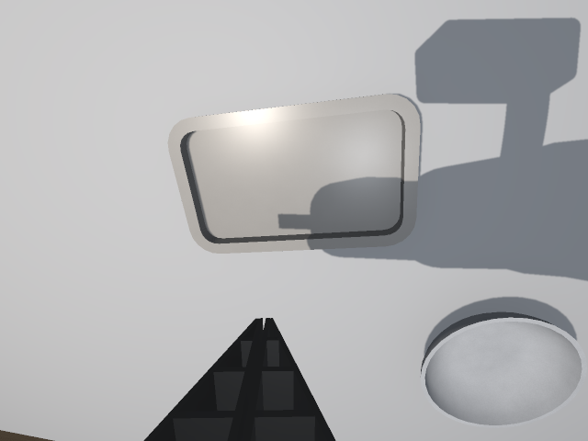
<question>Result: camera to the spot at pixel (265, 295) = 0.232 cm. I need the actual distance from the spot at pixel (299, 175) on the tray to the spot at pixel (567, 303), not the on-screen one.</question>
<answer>0.205 metres</answer>
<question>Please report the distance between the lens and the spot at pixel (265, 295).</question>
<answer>It looks closer to 0.232 metres, so I'd double-check that 0.232 cm.</answer>
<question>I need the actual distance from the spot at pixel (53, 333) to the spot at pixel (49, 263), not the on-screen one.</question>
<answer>0.081 metres</answer>
